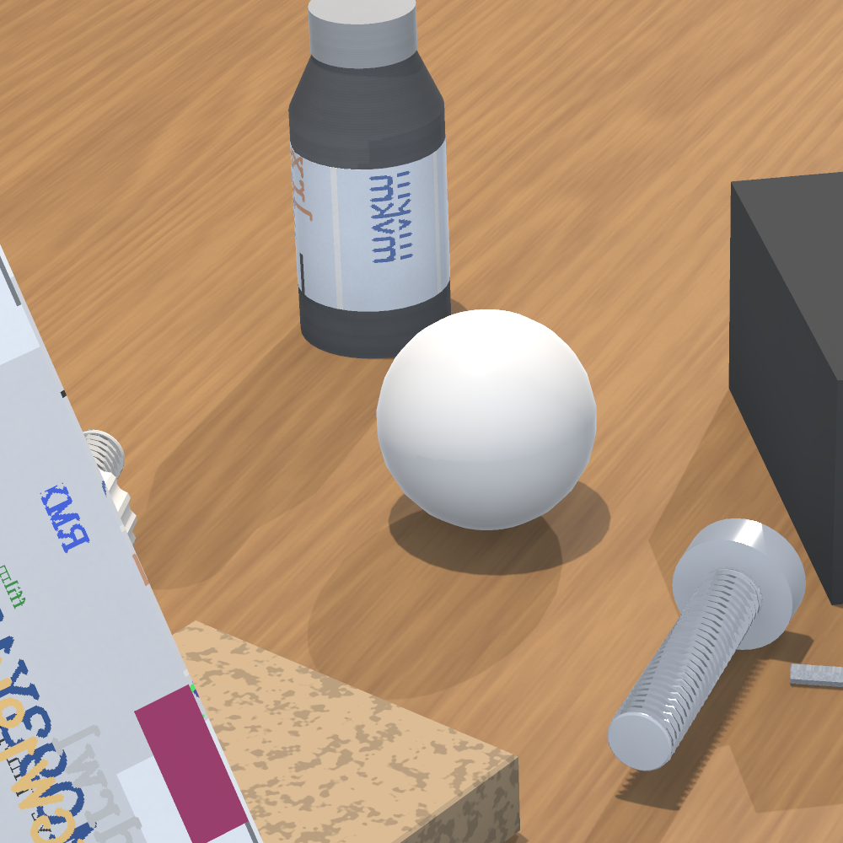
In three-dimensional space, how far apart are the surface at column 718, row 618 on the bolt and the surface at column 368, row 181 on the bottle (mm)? around 203 mm
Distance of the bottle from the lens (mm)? around 956 mm
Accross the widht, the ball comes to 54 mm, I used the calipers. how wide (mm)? 54 mm
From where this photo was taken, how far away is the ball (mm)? around 833 mm
